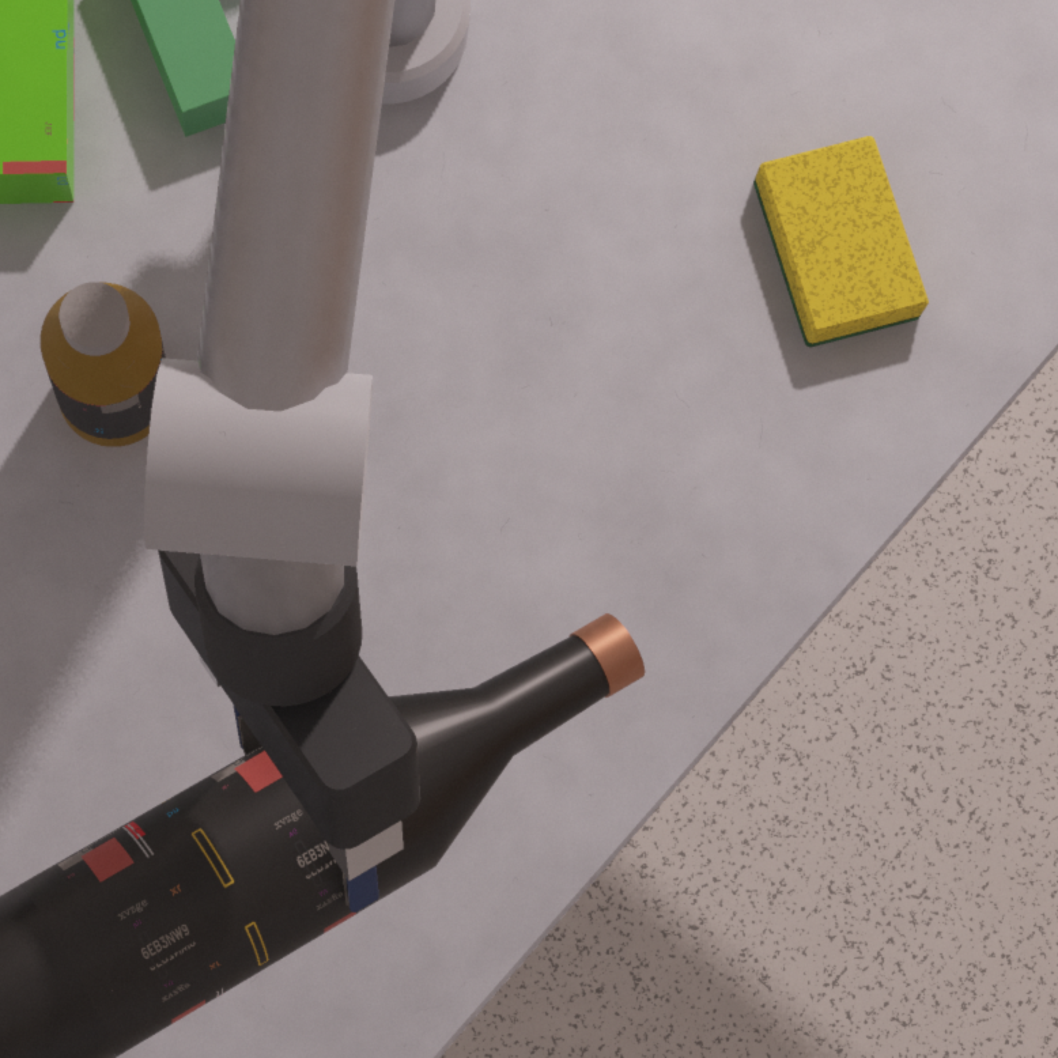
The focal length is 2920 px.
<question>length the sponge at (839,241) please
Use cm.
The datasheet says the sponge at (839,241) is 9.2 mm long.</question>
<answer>I think there's been a mix-up: it looks like 9.2 centimeters, not 9.2 mm.</answer>
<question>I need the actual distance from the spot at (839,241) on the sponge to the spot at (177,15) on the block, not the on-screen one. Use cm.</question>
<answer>33.6 centimeters</answer>
